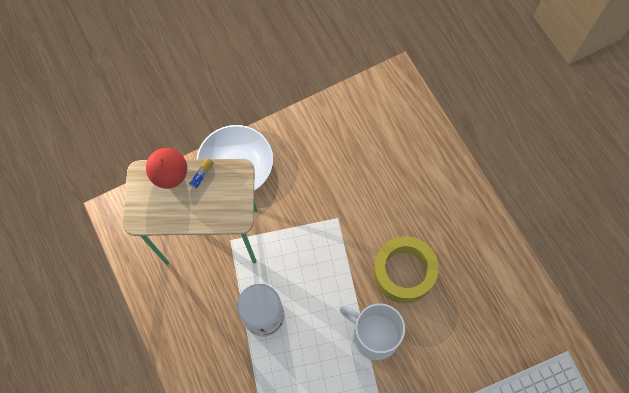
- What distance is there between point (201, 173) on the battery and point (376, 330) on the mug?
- 42.7 centimetres
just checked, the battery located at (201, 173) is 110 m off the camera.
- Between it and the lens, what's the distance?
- I think there's been a mix-up: it looks like 112.8 centimetres, not 110 m.
